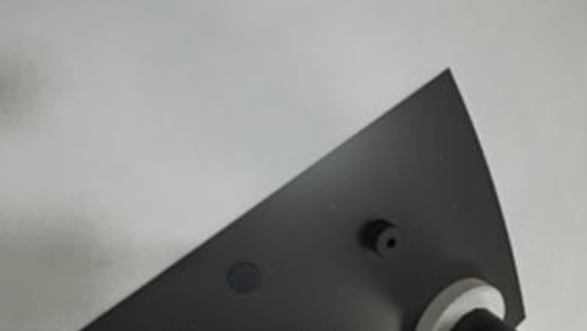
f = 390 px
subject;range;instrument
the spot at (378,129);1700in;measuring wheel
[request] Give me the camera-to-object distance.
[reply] Roughly 9.6in. The 1700in figure must have the wrong number or unit.
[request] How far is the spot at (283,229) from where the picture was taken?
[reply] 9.2in
